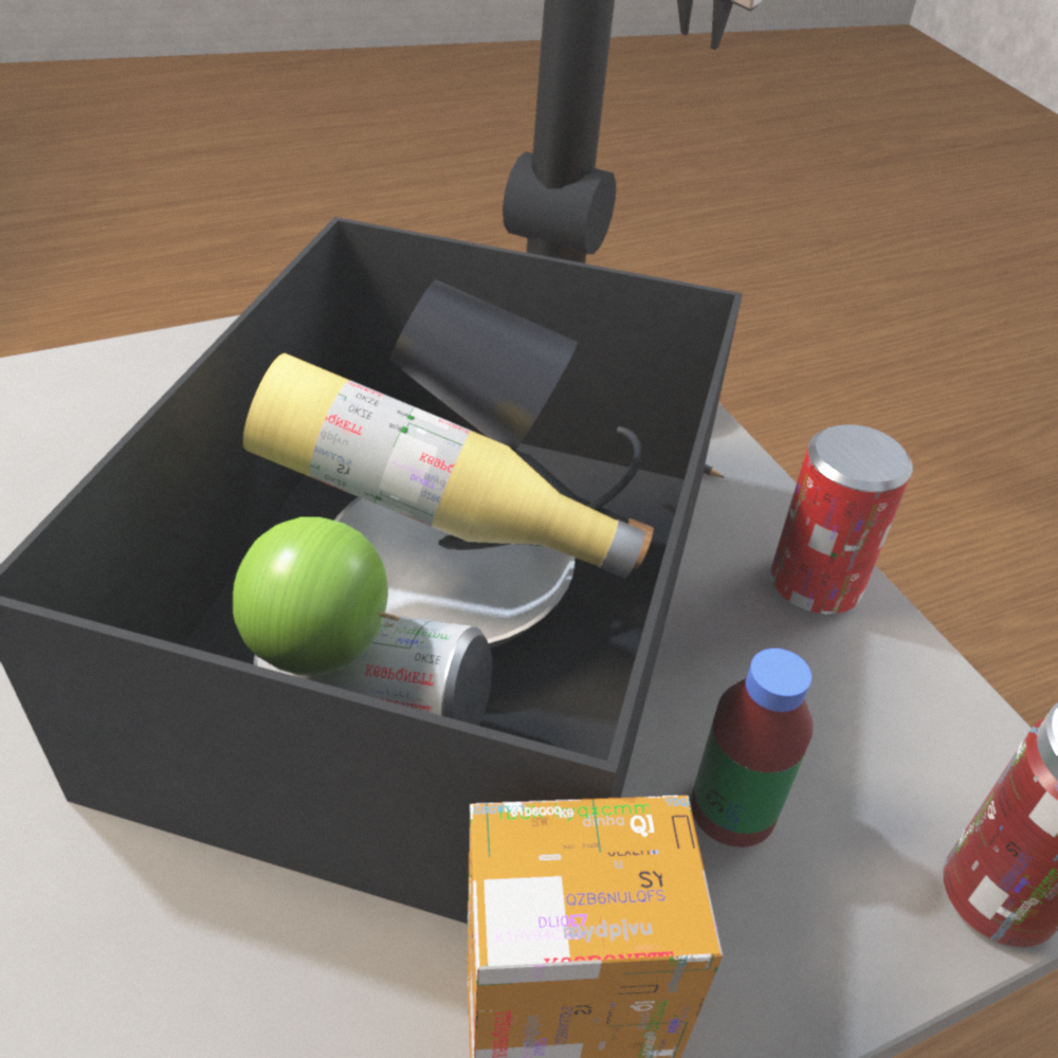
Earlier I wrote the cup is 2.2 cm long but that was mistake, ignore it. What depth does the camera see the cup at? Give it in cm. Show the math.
True span ≈ 9.5 cm
Edges: (407, 321), (547, 397)
Span in the image = √((547 - 407)² + (397 - 321)²) = 159 px
Focal length ≈ 1020 px
Distance = focal length · true span / span in the image = 1020 · 9.5 / 159 = 60.9 cm
